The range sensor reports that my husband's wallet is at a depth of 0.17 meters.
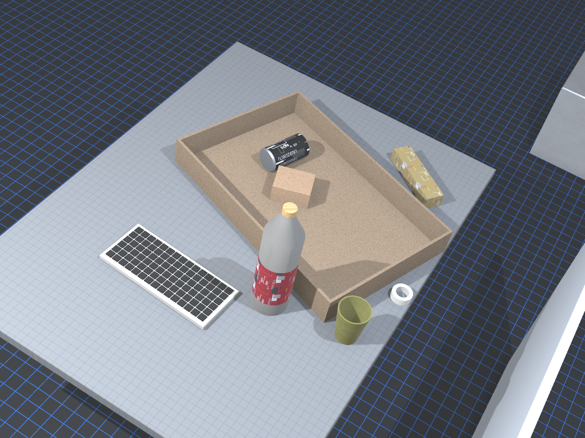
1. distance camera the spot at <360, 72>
3.72 meters
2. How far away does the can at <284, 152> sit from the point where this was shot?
2.14 meters
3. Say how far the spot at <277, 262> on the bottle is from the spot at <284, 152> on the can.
0.49 meters
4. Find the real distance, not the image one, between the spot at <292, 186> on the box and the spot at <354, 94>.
1.63 meters
